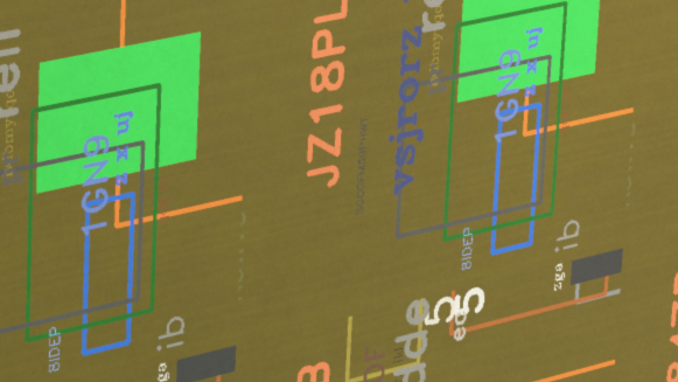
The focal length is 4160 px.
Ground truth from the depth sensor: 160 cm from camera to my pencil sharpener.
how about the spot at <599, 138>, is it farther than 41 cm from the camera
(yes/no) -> Yes
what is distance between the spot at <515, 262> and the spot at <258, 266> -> Looks like 4 cm.
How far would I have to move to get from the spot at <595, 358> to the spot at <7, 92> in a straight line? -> About 10.2 cm apart.
